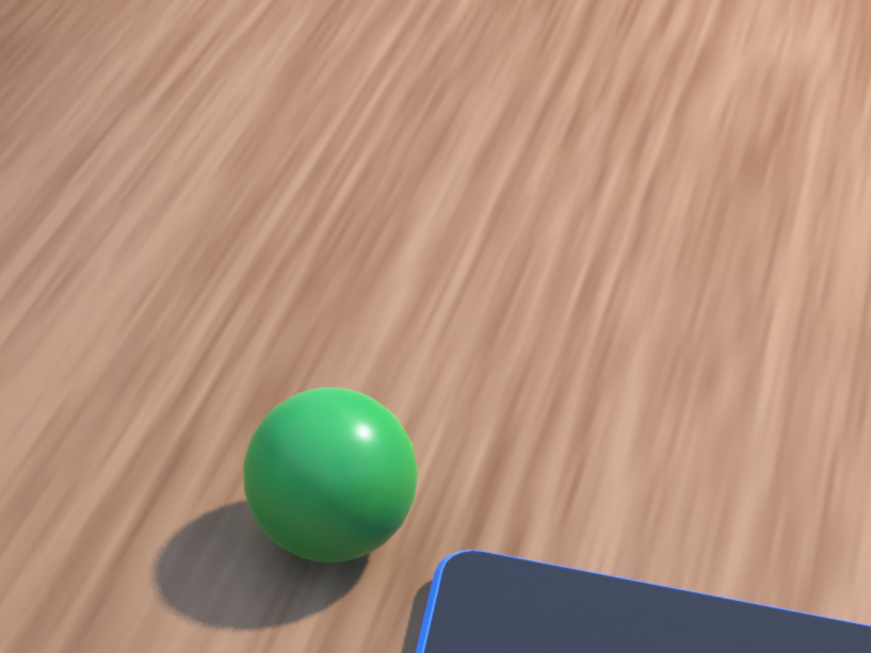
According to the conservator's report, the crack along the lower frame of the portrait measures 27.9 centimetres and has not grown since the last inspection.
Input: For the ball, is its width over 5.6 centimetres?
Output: No
